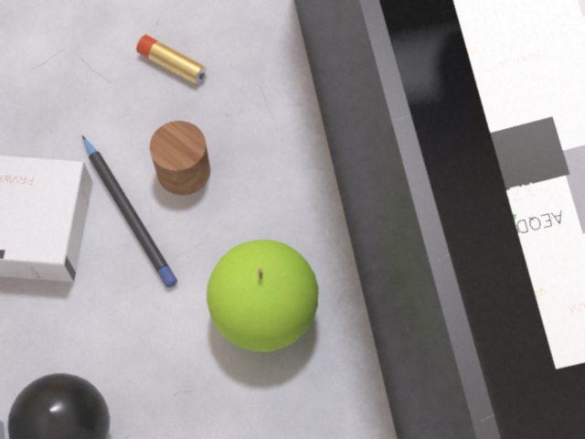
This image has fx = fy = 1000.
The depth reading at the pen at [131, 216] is 64.5cm.
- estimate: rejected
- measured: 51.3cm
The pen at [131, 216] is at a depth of 51.3cm.
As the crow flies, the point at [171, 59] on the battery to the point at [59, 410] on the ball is 20.6cm.
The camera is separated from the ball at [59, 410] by 43.4cm.
